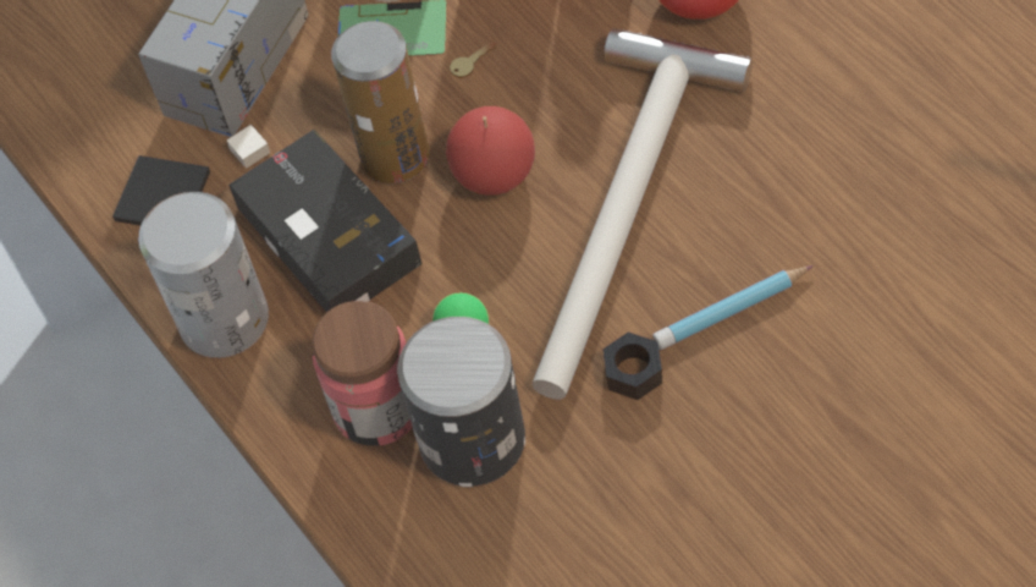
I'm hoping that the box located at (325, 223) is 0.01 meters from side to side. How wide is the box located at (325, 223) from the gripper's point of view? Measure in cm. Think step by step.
Distance ≈ 144.7 cm
Endpoints: (282, 261), (367, 188)
Size in pixels = √((367 − 282)² + (261 − 188)²) = 112 px
Focal length ≈ 1980 px
True size = distance × size in pixels / focal length = 144.7 × 112 / 1980 = 8.2 cm
